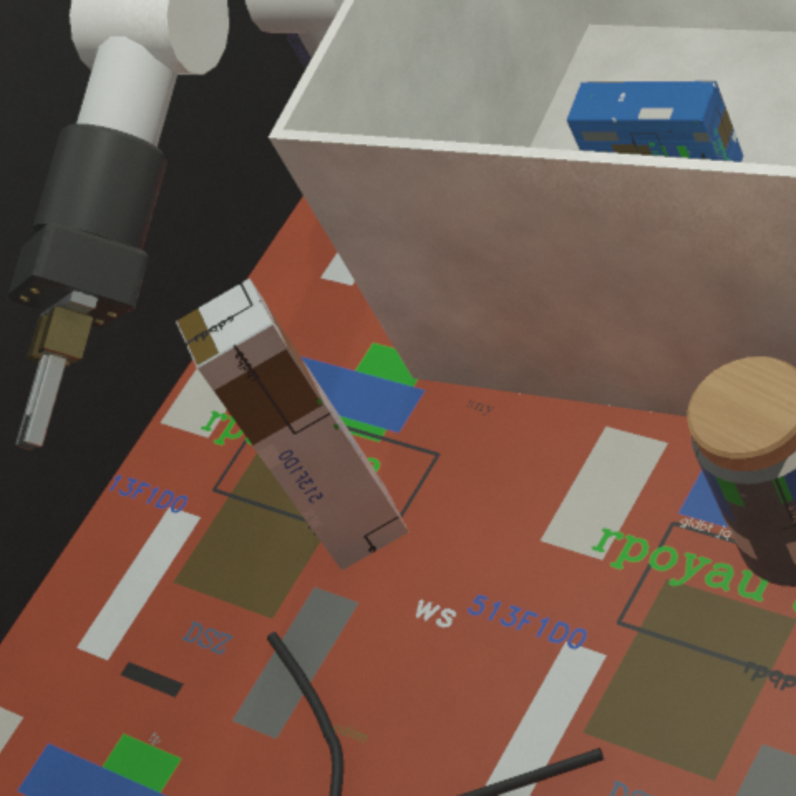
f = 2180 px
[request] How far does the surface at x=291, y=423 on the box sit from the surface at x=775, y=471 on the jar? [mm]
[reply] 263 mm
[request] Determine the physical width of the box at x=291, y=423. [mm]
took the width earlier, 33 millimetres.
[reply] 33 mm
